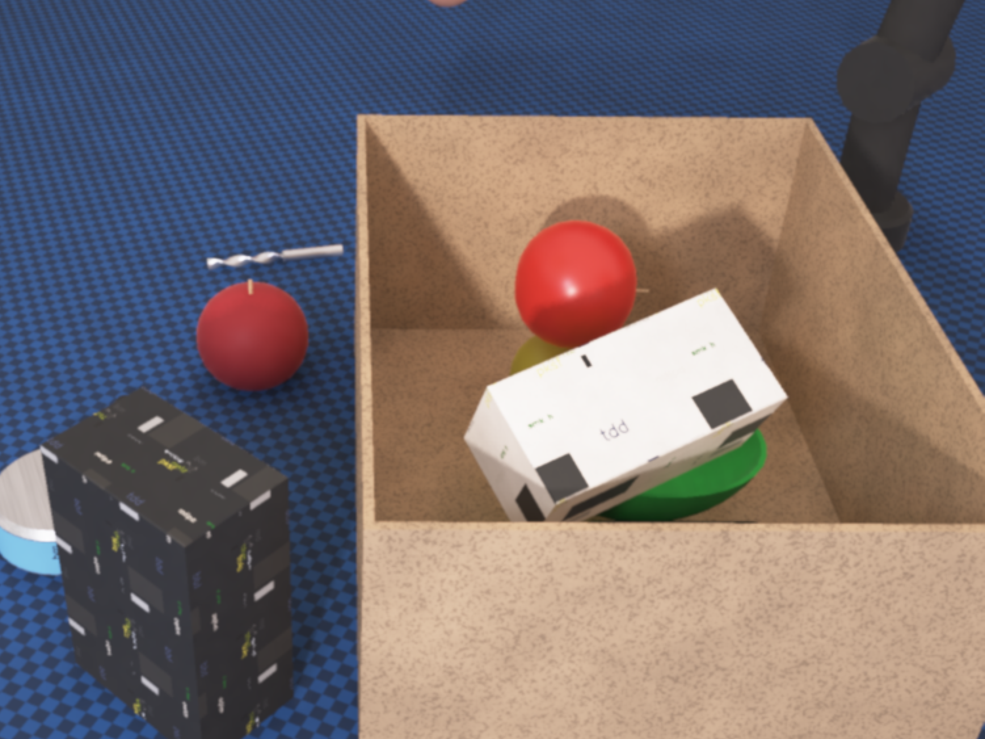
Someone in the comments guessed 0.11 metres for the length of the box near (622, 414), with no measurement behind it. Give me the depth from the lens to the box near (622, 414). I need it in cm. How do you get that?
True size ≈ 14.6 cm
Opposite edges: (485, 477), (756, 349)
Apparent size = √((756 - 485)² + (477 - 349)²) = 300 px
Focal length ≈ 1360 px
Depth = focal length × true size / apparent size = 1360 × 14.6 / 300 = 66.2 cm
